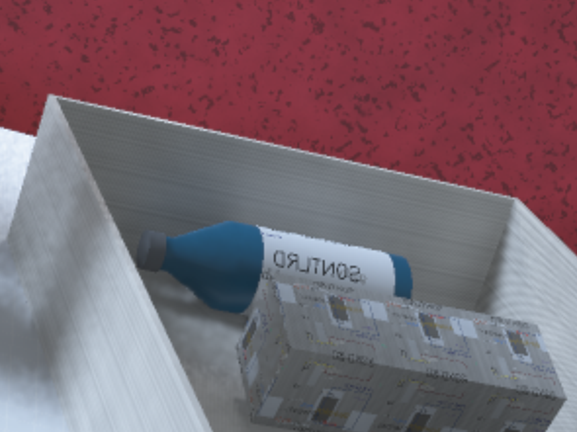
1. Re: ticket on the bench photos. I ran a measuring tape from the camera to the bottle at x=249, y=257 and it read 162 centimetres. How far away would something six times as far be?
972 centimetres.
